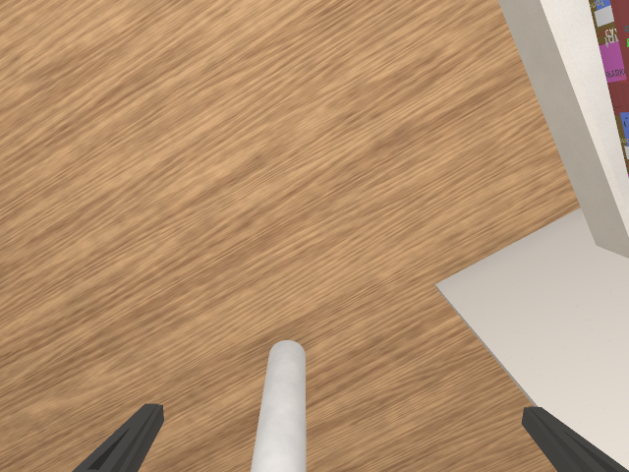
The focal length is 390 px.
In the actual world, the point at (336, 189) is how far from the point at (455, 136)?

They're about 10.9 in apart.

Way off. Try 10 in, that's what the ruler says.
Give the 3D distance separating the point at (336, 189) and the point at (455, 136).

I'll go with the given 10 in.

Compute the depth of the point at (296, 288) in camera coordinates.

The camera is 33.4 in from the point at (296, 288).

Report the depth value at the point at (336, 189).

The camera is 31.3 in from the point at (336, 189).

